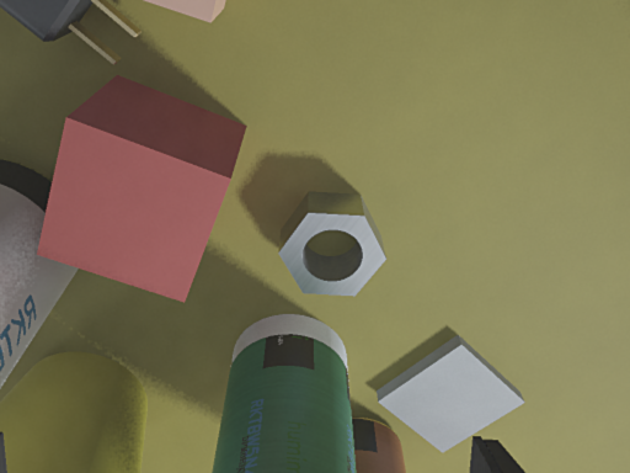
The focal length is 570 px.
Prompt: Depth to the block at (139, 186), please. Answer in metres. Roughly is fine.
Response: 0.18

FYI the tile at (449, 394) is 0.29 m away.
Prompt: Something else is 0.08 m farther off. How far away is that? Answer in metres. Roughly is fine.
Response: 0.37

